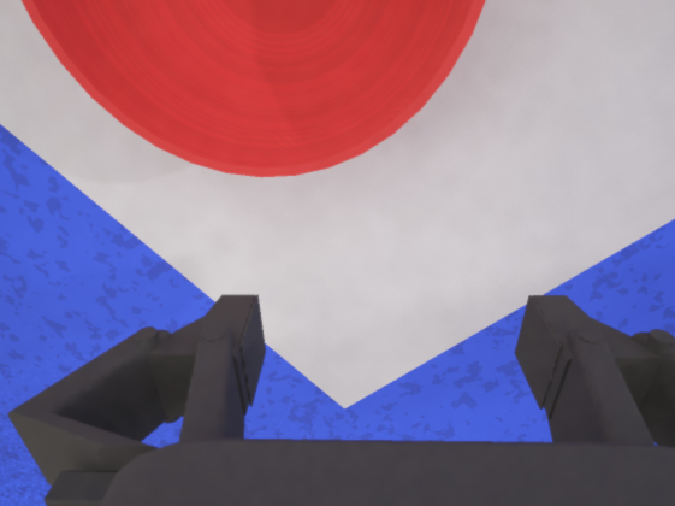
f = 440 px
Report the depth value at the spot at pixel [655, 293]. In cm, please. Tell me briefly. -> Somewhere near 21.1 centimetres.
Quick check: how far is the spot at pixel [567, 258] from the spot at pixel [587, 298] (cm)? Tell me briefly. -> I get 2.7 centimetres.
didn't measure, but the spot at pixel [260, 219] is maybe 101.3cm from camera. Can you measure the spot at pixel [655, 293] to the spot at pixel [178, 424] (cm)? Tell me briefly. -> It comes to 27.8 centimetres.
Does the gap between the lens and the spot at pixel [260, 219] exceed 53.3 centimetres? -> no
